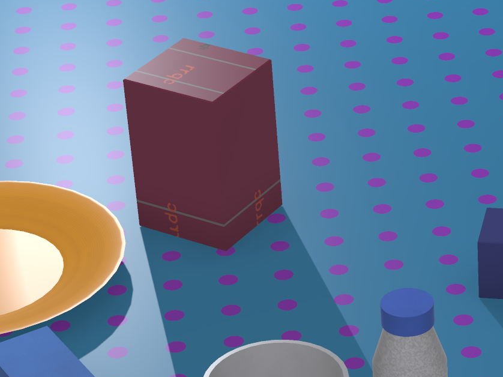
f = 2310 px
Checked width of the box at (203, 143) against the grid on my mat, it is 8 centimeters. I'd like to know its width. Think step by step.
Actual span: about 8.0 cm (your figure)
Answer: 8.0 cm
